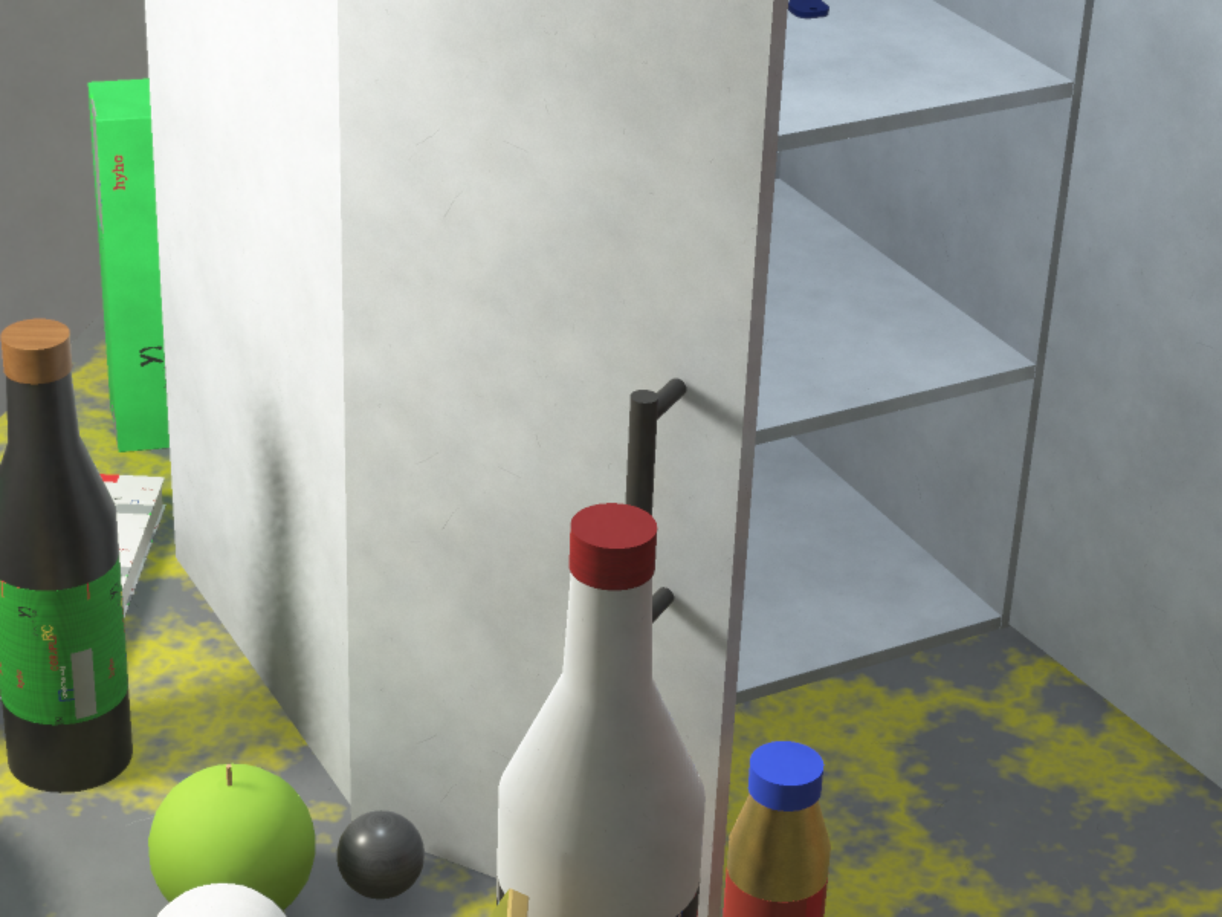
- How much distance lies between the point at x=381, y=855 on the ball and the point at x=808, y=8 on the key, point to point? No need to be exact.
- About 47 cm.
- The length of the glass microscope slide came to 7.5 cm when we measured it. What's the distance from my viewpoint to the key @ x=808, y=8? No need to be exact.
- About 130 cm.
